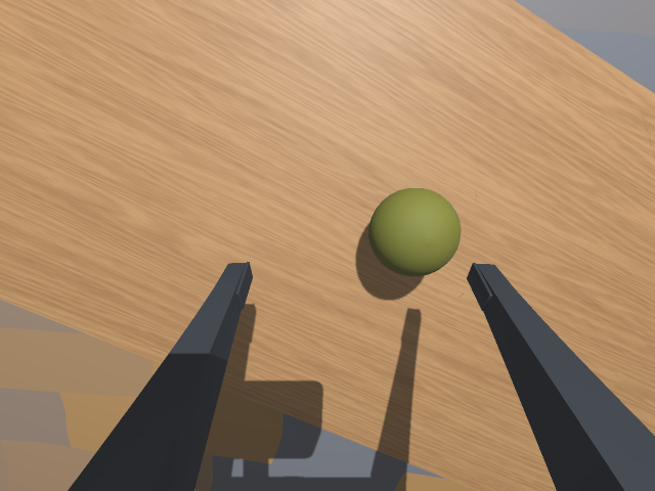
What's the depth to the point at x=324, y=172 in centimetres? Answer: Approx. 15.9 centimeters.
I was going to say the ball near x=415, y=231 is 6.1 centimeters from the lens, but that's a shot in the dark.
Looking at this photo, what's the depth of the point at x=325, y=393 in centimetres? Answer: Approx. 18.6 centimeters.
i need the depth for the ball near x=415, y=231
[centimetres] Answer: Approx. 12.5 centimeters.
